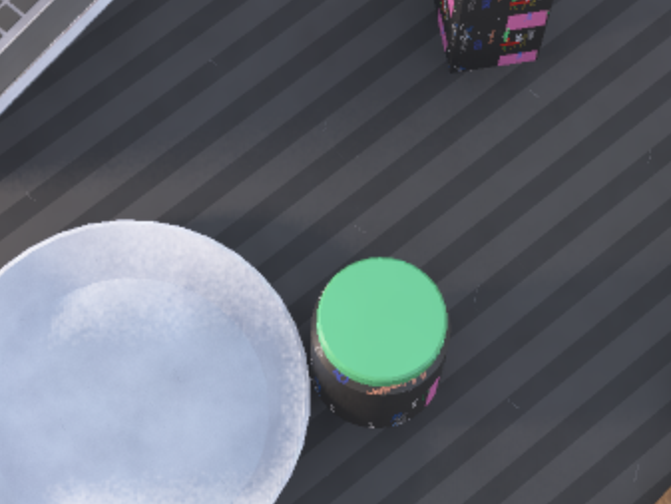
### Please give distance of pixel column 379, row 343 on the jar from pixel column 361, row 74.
0.8ft

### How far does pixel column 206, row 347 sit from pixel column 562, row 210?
0.9ft

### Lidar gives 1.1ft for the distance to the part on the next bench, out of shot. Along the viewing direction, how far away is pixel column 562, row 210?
4.9ft

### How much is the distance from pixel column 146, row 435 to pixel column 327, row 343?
0.5ft

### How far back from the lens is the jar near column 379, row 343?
4.4ft

